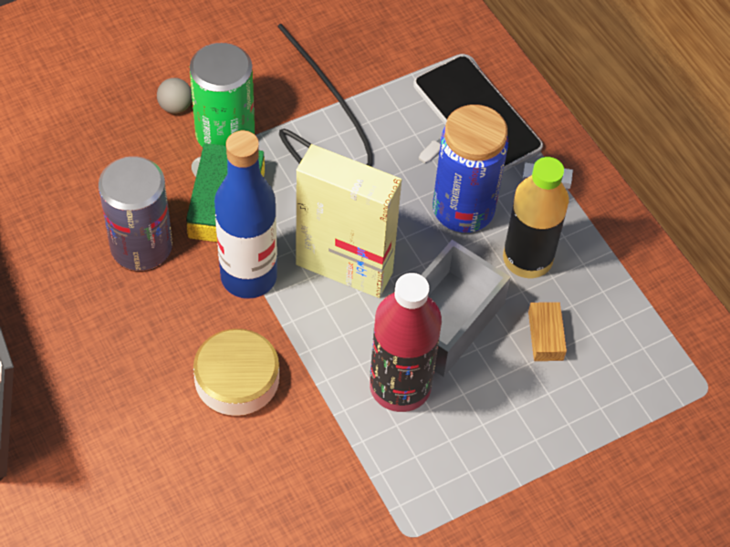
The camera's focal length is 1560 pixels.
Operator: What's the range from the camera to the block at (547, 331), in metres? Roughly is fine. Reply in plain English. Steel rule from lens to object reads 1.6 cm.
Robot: That 1.6 cm doesn't fit this picture. I'd estimate 1.6 meters.
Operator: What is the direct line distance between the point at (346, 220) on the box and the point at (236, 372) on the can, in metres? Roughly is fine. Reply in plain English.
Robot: roughly 0.2 meters
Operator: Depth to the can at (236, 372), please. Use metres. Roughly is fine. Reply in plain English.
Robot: Around 1.5 meters.
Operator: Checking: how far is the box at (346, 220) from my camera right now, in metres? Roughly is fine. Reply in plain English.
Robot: It's 1.5 meters away.
